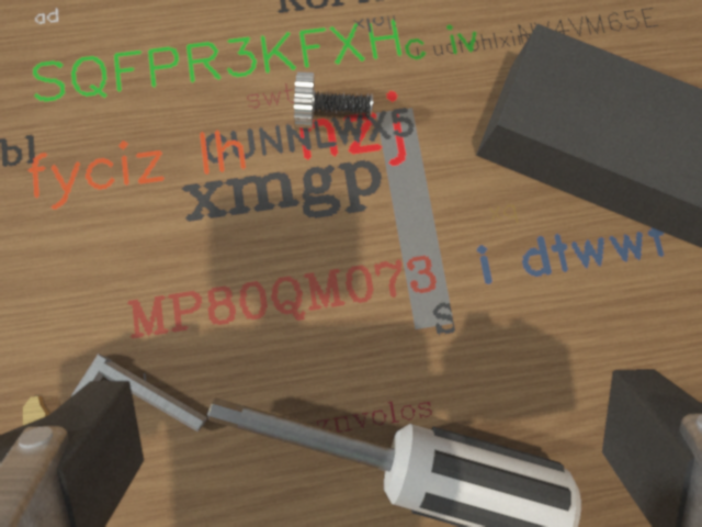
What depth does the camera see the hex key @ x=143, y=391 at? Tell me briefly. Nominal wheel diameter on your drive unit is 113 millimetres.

Looks like 181 millimetres.

